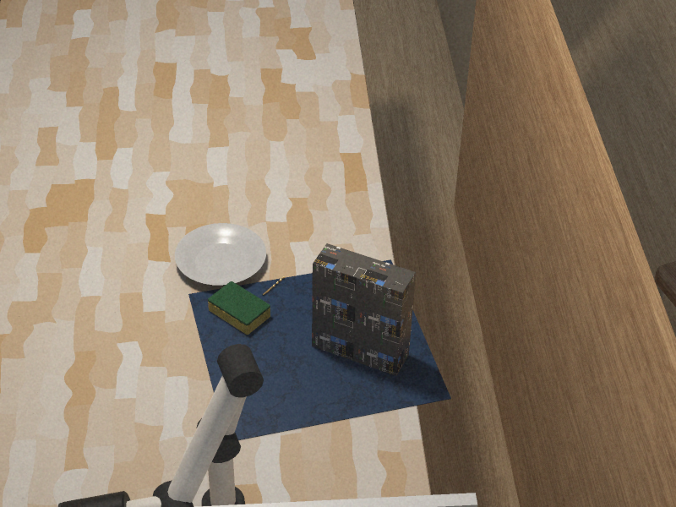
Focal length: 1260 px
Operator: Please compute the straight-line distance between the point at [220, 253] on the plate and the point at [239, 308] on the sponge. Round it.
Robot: 0.2 m
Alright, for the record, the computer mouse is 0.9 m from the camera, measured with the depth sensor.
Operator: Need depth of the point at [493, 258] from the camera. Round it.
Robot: 3.3 m
